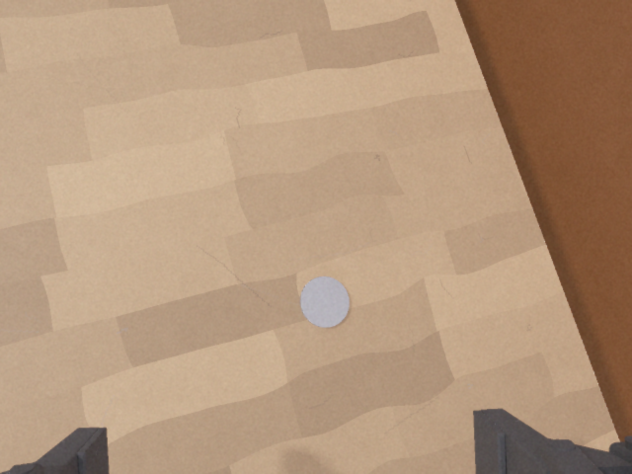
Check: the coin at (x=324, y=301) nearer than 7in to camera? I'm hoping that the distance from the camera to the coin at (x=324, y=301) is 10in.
No
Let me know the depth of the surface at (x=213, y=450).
8in
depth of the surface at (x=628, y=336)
15in
